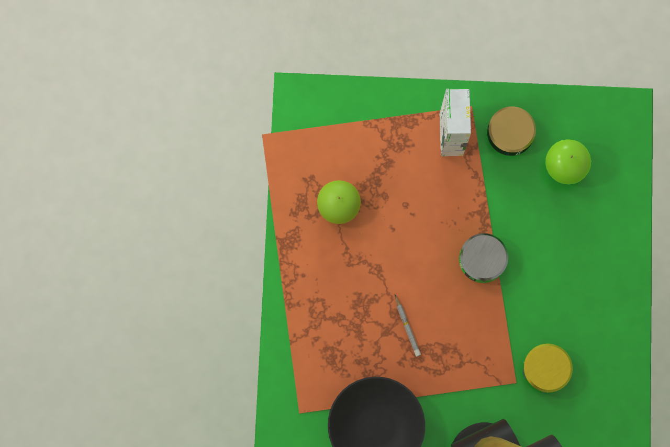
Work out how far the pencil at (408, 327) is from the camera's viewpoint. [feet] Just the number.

8.8

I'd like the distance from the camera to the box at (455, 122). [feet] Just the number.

8.5

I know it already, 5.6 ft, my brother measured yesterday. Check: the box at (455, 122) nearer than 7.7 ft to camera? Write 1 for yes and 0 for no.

1

